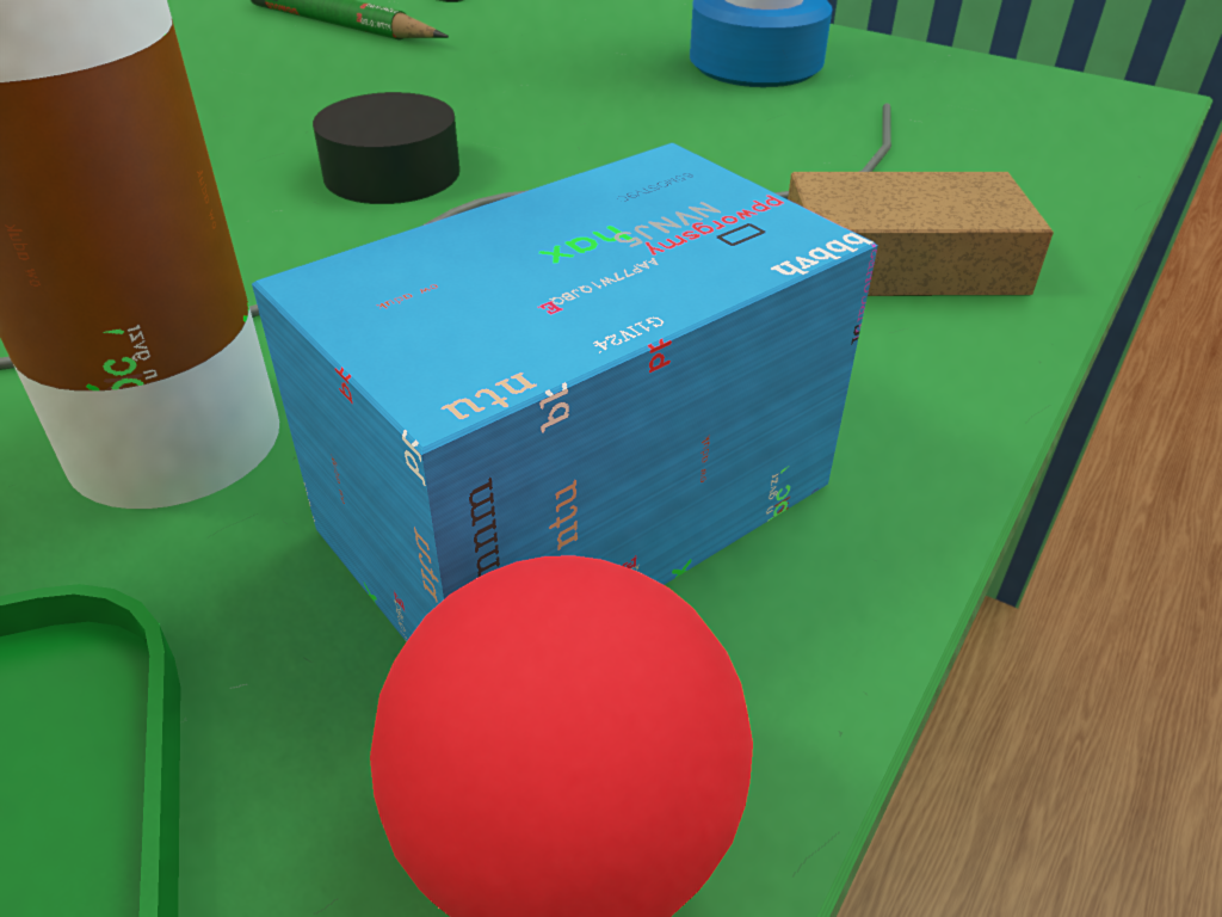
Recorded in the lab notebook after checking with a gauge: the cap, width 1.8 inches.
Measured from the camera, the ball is 4.6 inches away.
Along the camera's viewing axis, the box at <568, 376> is 6 inches out.
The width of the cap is 1.8 inches.
